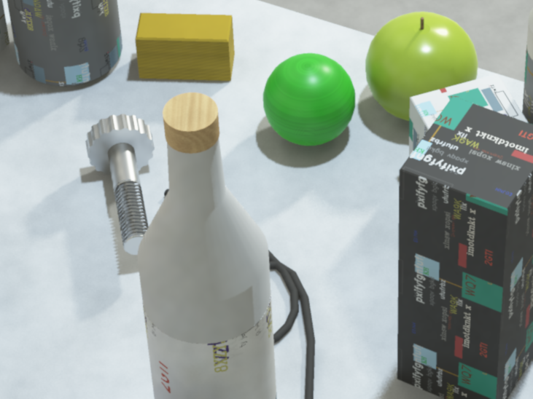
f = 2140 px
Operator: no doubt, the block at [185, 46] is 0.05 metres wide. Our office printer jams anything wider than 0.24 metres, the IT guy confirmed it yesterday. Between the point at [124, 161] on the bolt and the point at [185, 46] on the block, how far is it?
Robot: 0.12 metres
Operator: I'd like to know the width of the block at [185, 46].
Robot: 0.05 metres
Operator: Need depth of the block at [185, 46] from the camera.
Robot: 1.62 metres
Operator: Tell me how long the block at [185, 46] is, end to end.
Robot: 0.07 metres
